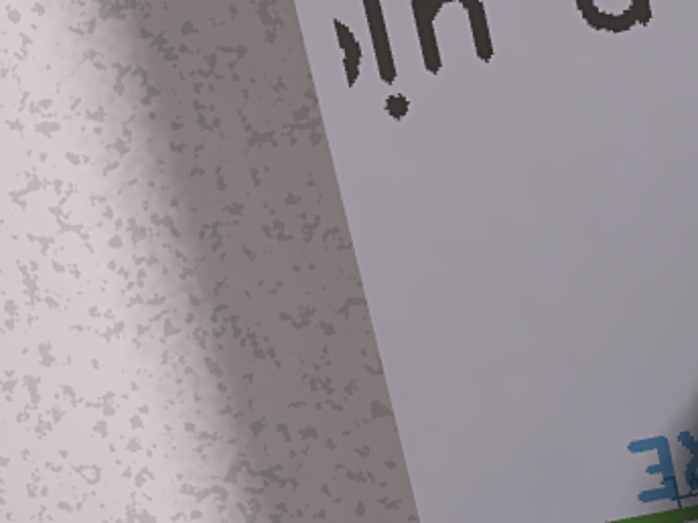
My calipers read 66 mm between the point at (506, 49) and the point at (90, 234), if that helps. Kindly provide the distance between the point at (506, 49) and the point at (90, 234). 66 mm.
